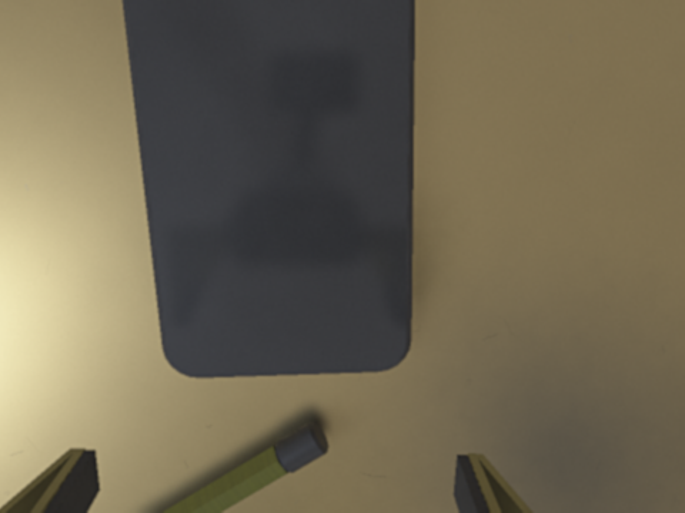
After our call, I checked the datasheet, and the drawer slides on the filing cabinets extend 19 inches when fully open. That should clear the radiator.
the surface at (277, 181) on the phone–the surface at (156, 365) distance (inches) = 3
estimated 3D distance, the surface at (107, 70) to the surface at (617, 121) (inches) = 6
